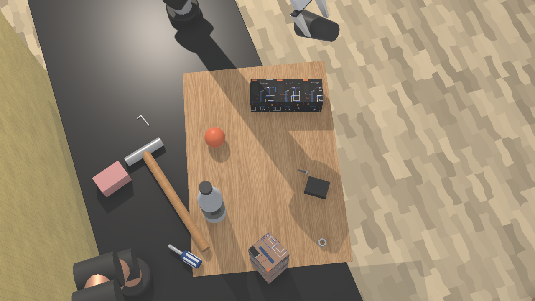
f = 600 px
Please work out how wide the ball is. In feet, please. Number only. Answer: 0.2
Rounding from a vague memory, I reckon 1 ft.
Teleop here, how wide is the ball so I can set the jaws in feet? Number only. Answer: 0.2
